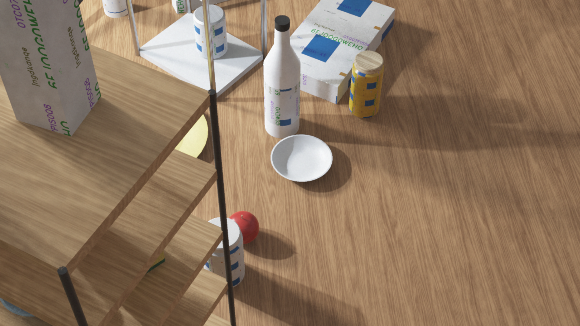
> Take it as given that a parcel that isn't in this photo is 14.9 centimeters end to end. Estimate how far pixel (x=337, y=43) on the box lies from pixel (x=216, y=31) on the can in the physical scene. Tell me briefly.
Looks like 28.4 centimeters.
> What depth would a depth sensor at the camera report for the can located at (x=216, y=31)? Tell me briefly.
Approximately 184 centimeters.
